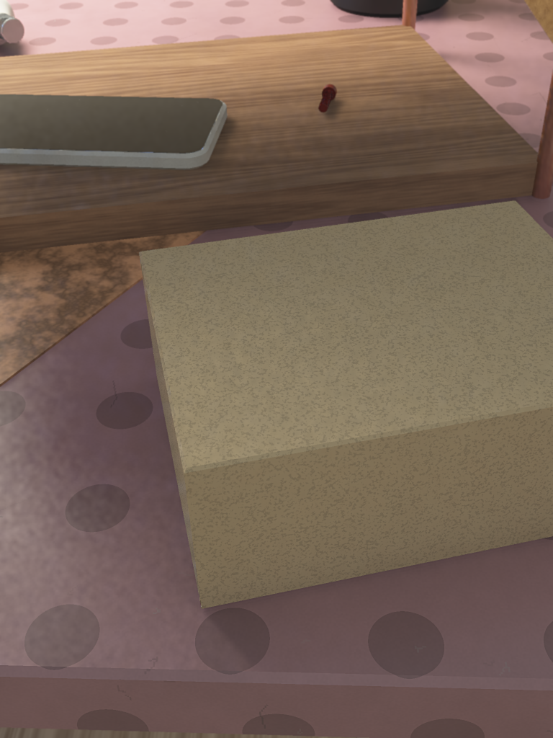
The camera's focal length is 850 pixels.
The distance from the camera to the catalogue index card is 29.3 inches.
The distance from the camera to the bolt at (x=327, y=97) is 17.7 inches.
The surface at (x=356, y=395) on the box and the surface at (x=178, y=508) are 2.9 inches apart.
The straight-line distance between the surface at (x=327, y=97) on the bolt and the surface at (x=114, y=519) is 11.1 inches.
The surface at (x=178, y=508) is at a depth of 10.1 inches.
